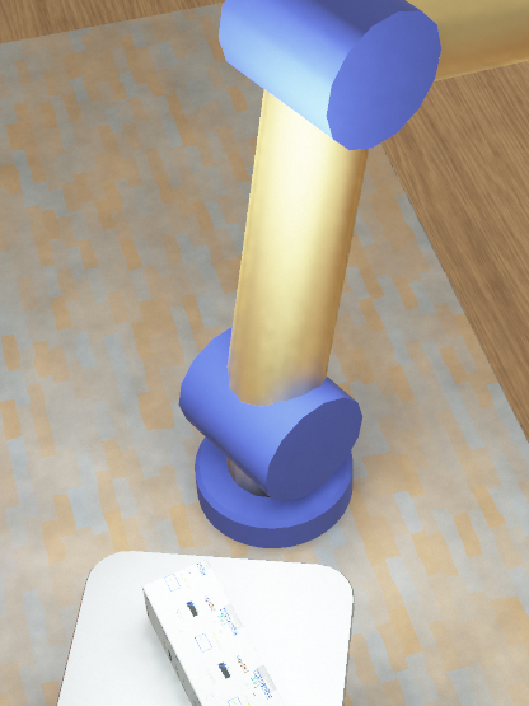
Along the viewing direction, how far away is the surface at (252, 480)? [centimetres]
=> 118.4
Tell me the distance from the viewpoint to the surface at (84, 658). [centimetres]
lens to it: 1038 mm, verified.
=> 103.8
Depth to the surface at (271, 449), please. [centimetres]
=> 114.1
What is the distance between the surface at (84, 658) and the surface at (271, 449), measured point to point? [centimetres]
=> 20.8
